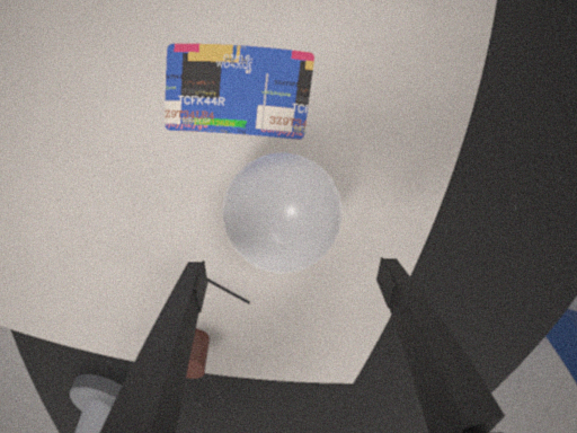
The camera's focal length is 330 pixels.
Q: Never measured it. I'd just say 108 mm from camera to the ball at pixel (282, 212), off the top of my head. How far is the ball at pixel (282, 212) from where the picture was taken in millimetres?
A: 150 mm
